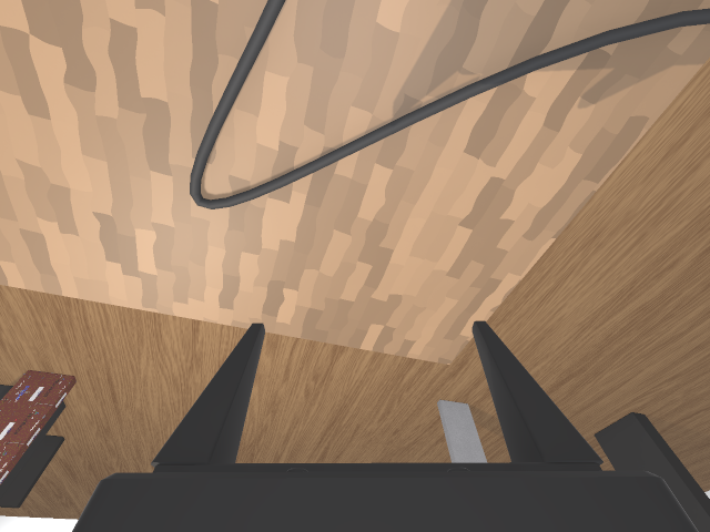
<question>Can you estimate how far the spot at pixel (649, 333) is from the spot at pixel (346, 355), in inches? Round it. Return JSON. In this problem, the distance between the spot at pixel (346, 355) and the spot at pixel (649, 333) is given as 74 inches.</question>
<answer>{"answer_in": 74}</answer>
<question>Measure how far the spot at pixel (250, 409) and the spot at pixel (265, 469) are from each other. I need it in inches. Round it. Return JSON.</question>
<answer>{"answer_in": 102}</answer>
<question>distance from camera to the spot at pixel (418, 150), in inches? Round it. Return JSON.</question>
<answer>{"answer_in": 8}</answer>
